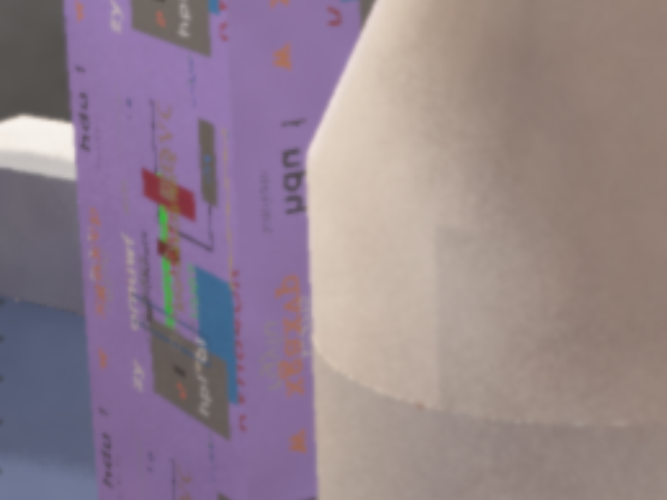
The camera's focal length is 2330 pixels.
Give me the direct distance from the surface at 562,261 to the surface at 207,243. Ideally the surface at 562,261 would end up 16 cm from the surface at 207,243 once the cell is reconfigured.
12 cm
